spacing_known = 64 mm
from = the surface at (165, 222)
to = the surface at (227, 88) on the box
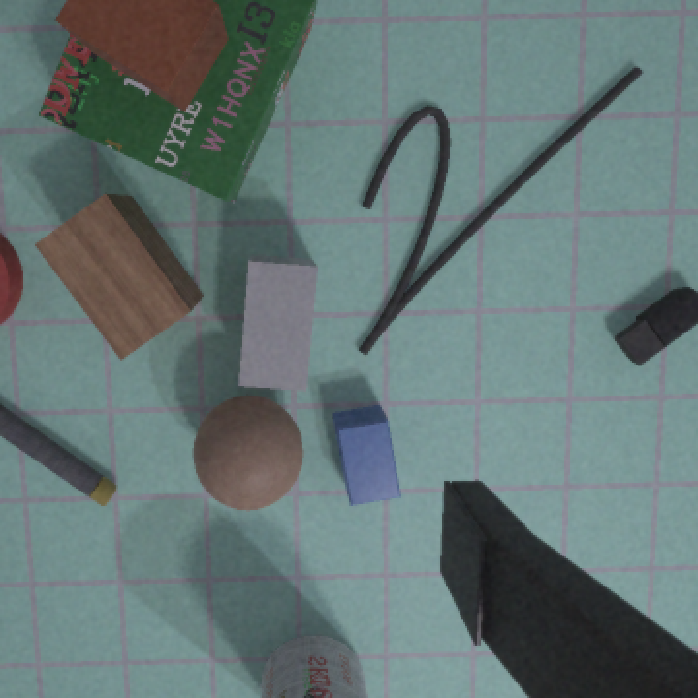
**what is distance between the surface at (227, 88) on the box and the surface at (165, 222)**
64 mm

